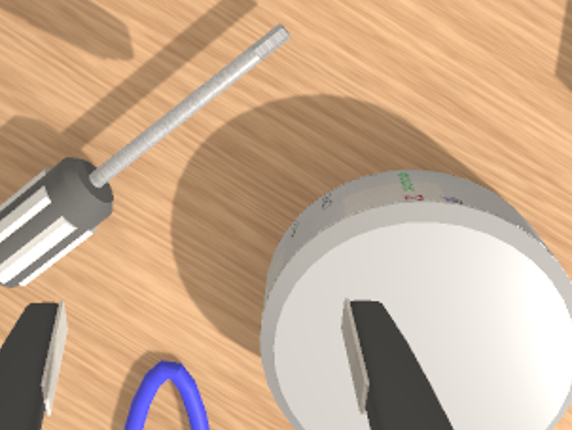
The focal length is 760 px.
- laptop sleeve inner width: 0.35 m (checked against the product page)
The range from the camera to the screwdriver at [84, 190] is 0.212 m.
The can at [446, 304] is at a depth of 0.205 m.
